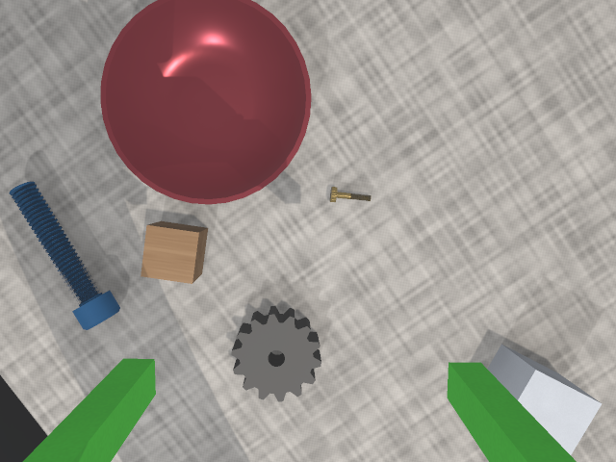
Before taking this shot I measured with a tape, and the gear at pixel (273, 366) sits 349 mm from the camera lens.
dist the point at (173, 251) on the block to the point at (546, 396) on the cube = 274 mm
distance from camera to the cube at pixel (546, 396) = 329 mm
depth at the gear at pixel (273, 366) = 349 mm
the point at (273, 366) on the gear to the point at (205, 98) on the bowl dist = 204 mm
